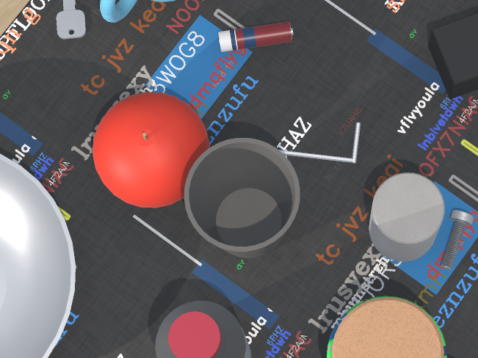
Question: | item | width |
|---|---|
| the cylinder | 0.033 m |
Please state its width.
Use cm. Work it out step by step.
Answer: True span ≈ 3.3 cm (from the question)
No estimate is needed, so the answer is 3.3 cm.
